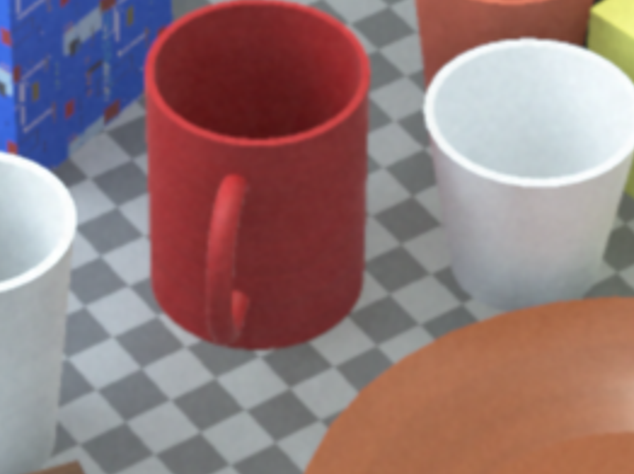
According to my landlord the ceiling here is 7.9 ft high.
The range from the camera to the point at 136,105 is 5.2 ft.
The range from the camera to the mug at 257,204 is 4.7 ft.
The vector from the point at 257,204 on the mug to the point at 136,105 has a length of 0.6 ft.
